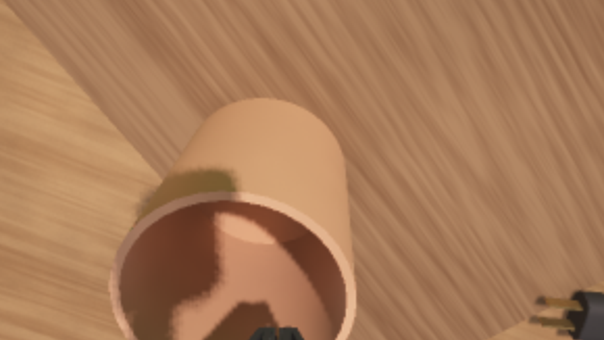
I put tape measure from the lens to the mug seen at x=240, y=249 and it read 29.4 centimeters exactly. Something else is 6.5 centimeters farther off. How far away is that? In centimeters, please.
35.9 centimeters
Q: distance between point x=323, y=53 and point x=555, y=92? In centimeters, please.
~12.2 centimeters
